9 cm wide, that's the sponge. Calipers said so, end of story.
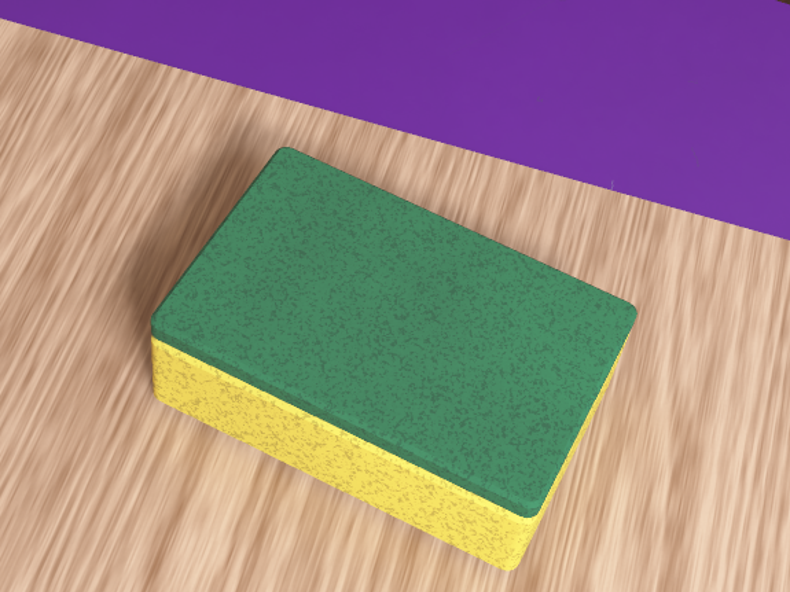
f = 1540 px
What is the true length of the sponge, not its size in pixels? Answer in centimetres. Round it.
13 cm.
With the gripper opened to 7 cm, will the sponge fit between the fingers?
No.
